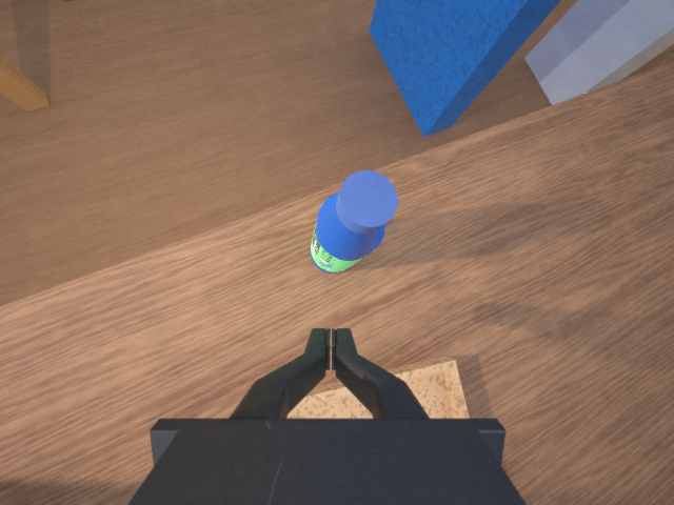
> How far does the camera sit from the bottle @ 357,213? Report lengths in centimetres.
13.1 cm
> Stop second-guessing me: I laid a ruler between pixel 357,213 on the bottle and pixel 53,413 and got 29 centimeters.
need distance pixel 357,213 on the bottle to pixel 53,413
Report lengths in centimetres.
29 cm
